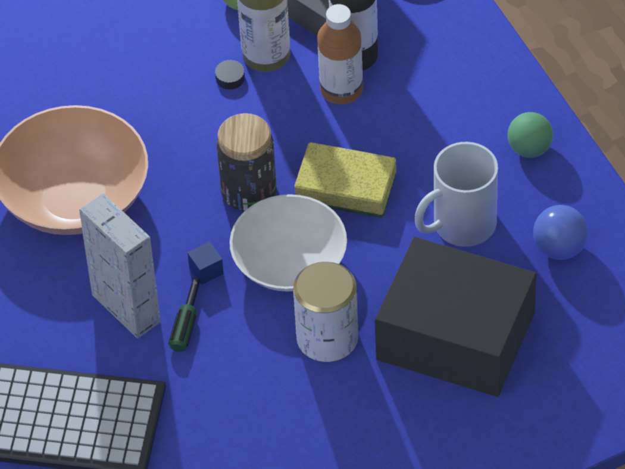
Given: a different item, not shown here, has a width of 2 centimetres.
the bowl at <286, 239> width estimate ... 14 centimetres
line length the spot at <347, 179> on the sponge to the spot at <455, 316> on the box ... 28 centimetres
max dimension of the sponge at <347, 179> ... 12 centimetres
